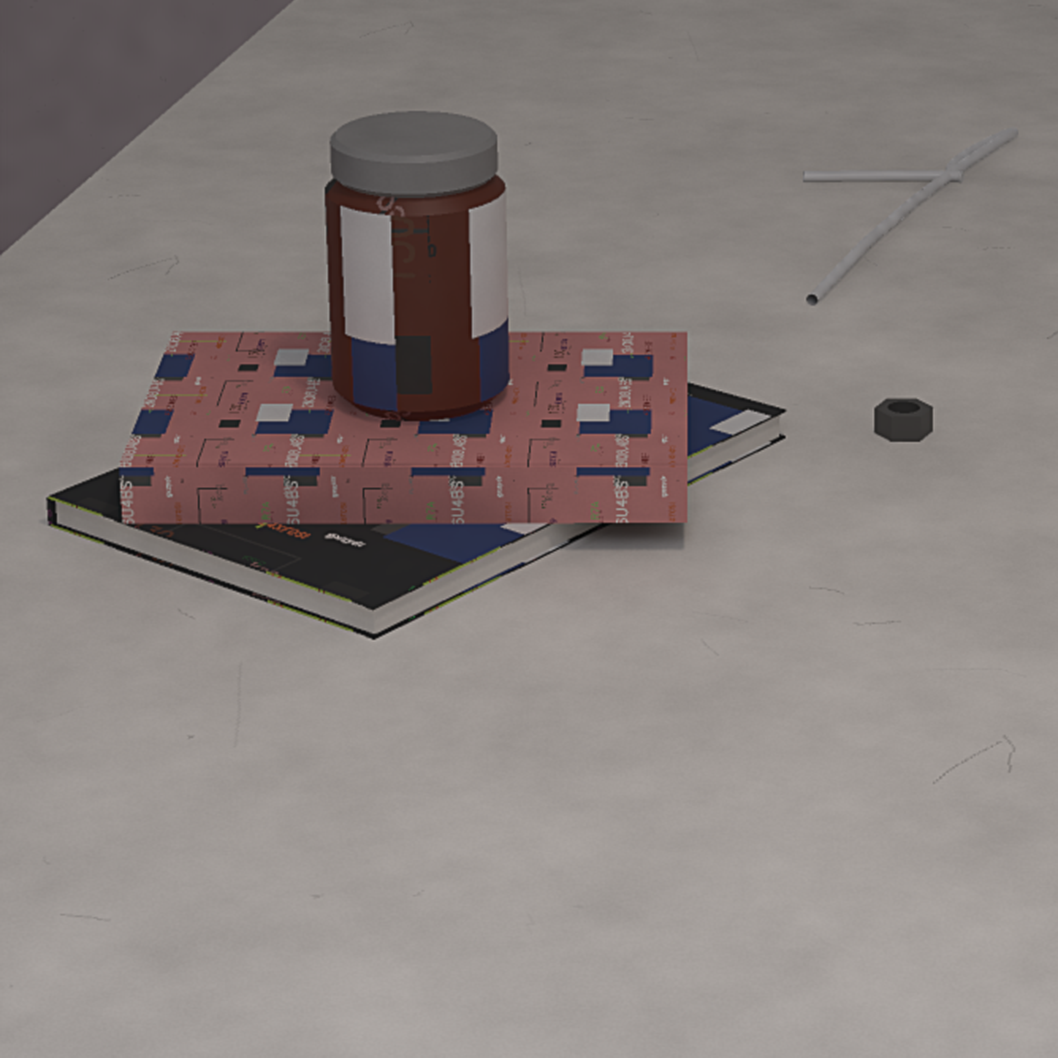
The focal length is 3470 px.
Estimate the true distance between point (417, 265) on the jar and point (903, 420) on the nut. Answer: 205 millimeters
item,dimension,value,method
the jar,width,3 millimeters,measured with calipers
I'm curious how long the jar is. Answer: 109 millimeters
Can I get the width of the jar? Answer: I think there's been a mix-up: it looks like 61 millimeters, not 3 millimeters.
